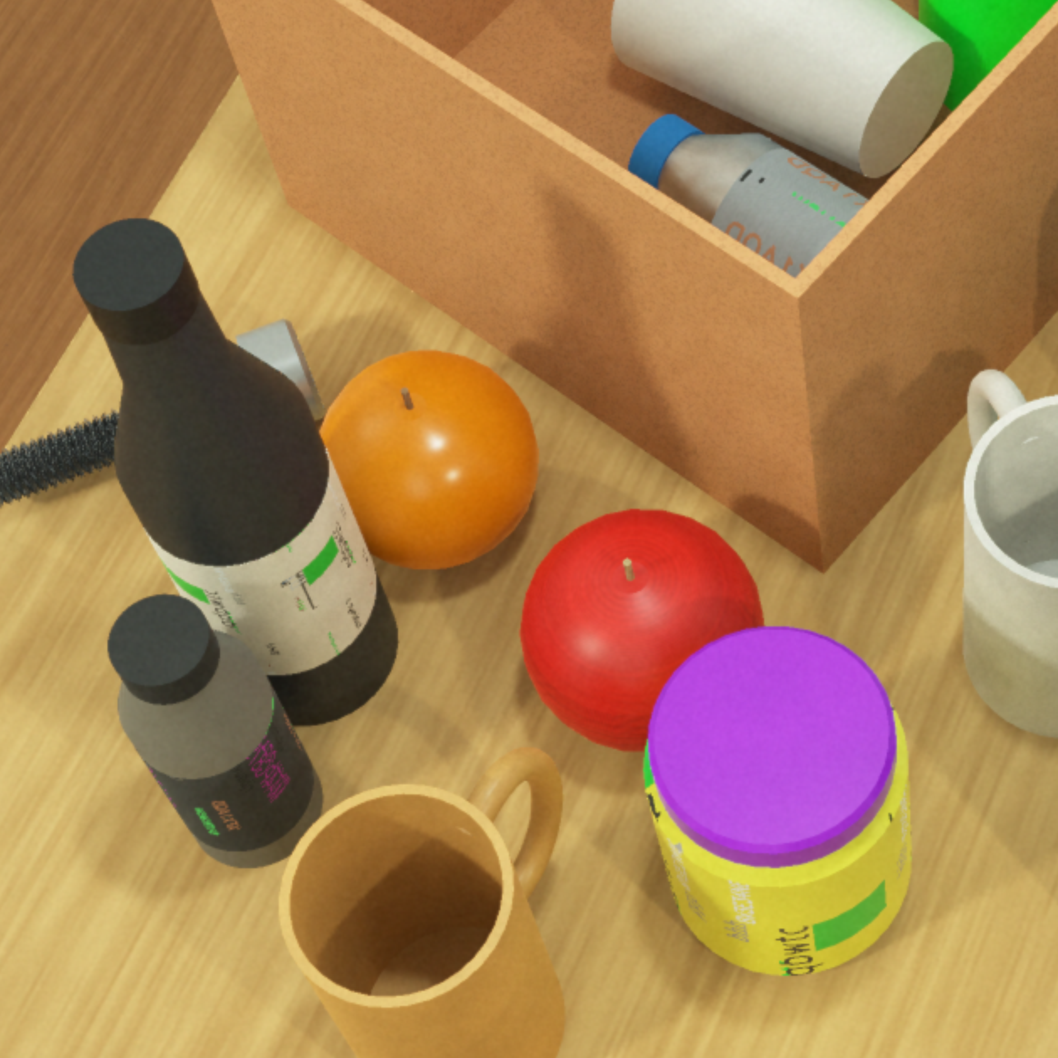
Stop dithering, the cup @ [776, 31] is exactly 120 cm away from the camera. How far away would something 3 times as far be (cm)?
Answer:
360 cm
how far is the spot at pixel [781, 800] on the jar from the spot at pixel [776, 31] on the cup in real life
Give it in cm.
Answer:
40 cm
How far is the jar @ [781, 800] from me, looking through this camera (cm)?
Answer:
97 cm
